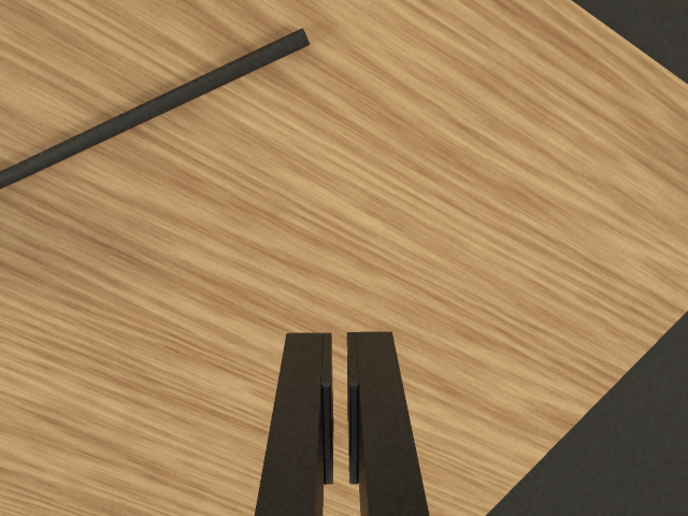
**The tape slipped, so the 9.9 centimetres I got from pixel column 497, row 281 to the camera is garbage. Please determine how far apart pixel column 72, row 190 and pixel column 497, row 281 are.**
12.2 centimetres.

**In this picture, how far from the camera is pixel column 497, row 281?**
15.1 centimetres.

